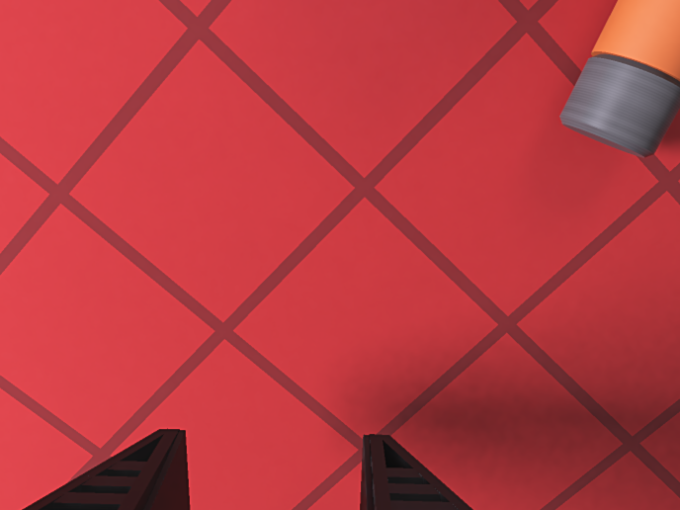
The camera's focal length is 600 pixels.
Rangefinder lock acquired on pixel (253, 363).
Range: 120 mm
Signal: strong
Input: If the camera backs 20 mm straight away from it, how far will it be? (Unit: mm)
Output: 140 mm
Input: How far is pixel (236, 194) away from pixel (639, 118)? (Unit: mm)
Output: 68 mm
